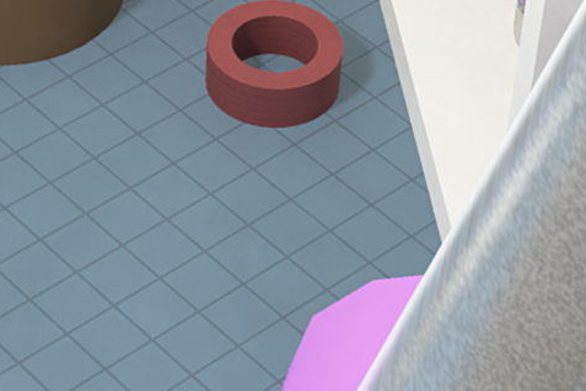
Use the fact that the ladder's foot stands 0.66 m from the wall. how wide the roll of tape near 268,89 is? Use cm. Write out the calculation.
Distance ≈ 88.1 cm
Edge pixels: (207, 63), (340, 63)
Size in the image = 340 - 207 = 133 px
Focal length ≈ 2420 px
True size = distance · size in the image / focal length = 88.1 · 133 / 2420 = 4.8 cm
